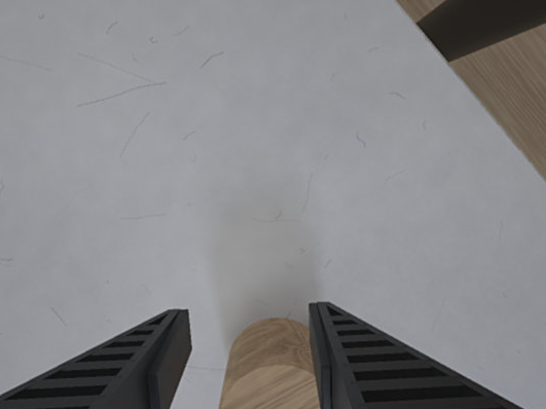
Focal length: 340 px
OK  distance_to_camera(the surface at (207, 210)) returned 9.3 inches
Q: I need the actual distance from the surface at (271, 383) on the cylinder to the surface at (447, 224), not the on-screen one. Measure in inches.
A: ~6.2 inches
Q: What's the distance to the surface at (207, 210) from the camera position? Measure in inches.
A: 9.3 inches
